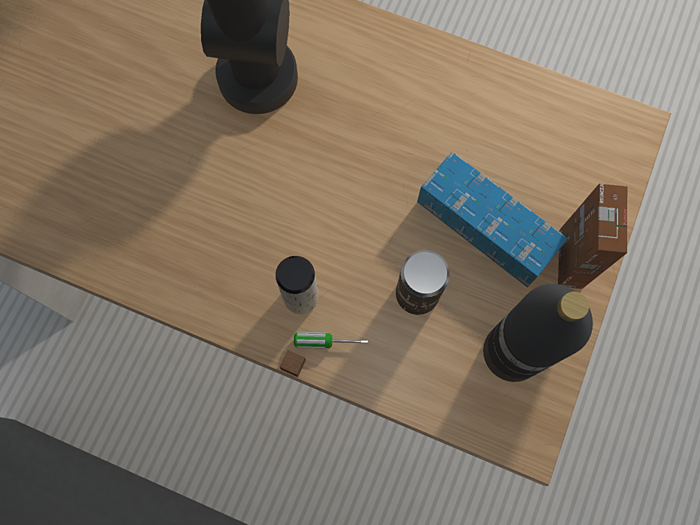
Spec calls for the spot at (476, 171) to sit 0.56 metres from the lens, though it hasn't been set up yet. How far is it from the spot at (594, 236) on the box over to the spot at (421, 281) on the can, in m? 0.231 metres.
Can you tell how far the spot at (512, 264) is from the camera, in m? 1.092 metres.
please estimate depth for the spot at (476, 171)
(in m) 1.106 metres.
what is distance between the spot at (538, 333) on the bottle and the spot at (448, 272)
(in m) 0.191 metres.
